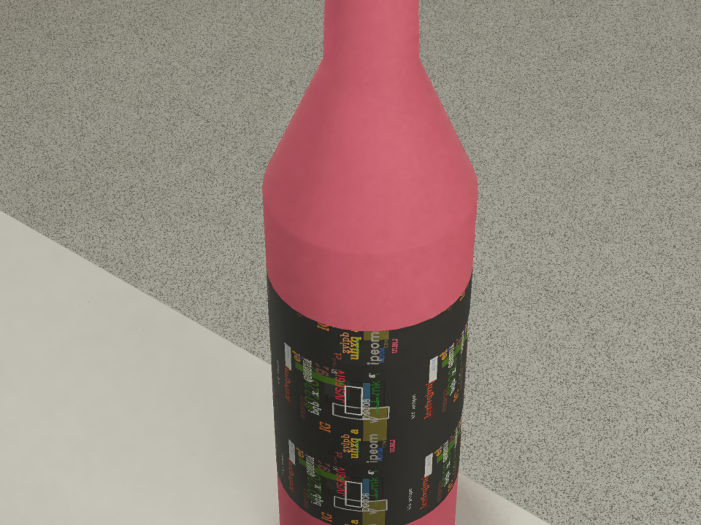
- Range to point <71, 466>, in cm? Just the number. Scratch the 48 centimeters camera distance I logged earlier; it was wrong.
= 67.4
